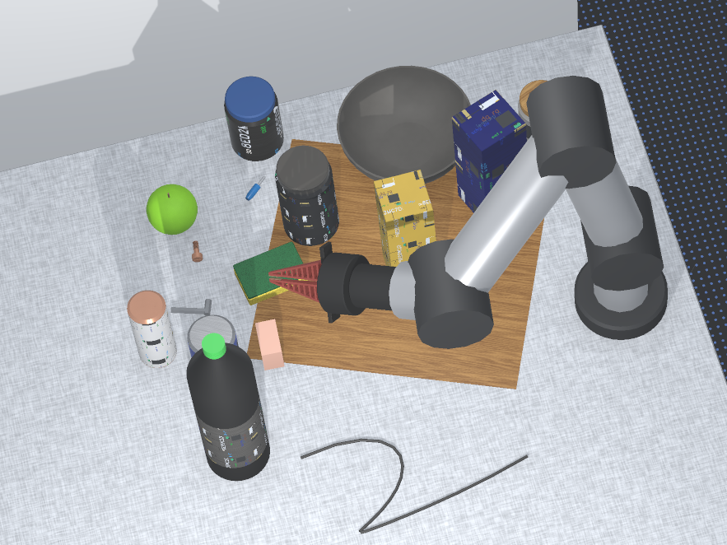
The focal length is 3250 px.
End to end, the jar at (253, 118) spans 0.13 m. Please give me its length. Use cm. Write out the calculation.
Physical size = 13.0 cm, as given
So the length is 13.0 cm.
